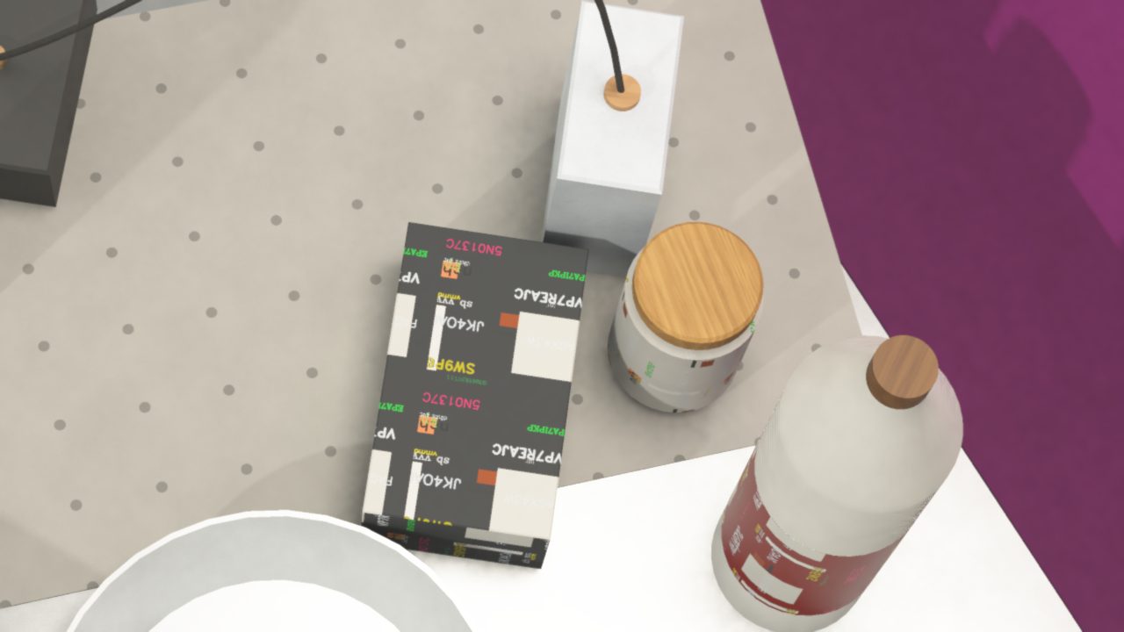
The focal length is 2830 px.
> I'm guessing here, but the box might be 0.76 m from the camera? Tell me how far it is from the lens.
about 1.51 m
